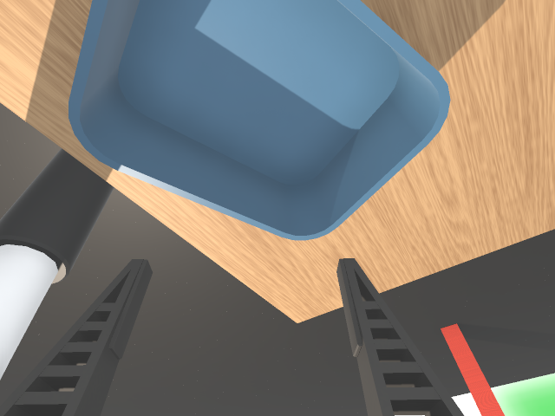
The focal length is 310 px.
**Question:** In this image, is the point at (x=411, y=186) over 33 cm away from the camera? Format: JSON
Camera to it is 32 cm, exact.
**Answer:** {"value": false}

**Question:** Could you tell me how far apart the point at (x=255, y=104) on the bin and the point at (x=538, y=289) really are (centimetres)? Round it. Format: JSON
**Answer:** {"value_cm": 247}

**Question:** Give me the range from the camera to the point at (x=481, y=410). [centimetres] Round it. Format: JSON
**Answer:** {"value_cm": 186}

